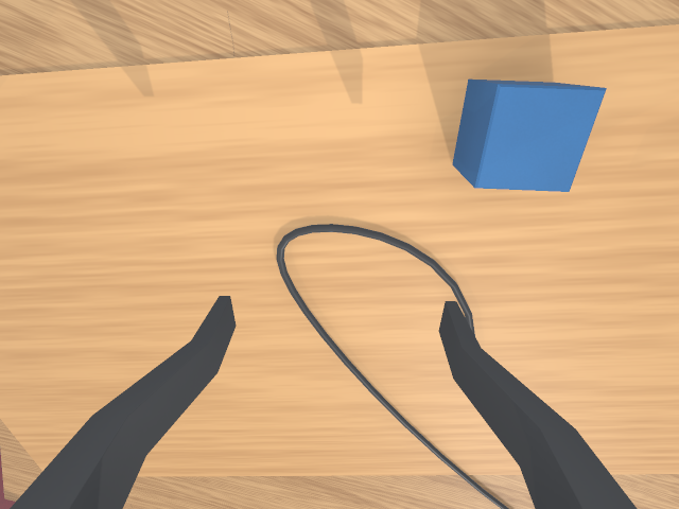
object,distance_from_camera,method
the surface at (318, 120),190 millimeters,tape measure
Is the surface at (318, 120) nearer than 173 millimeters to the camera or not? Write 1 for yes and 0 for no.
0
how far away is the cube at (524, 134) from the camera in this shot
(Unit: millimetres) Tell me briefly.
The depth is 149 millimeters.
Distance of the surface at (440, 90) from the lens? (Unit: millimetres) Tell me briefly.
The camera is 181 millimeters from the surface at (440, 90).
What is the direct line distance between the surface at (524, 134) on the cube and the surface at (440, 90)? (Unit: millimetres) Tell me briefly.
It comes to 53 millimeters.
